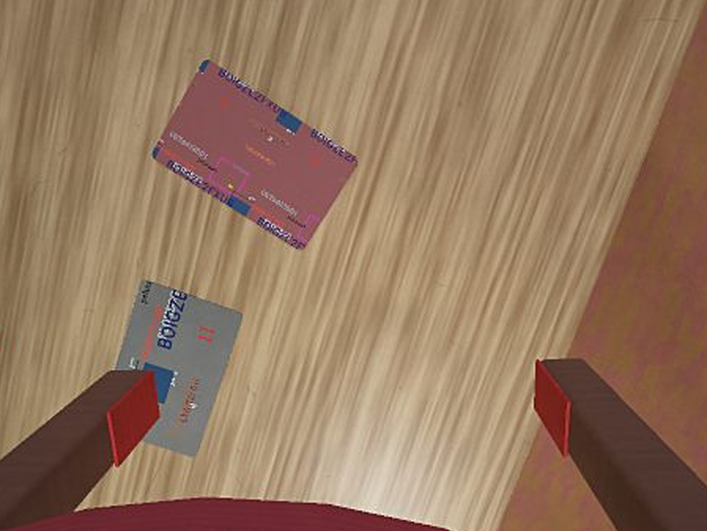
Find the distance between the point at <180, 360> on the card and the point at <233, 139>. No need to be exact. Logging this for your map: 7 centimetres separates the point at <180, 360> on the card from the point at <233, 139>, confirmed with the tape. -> 7 centimetres
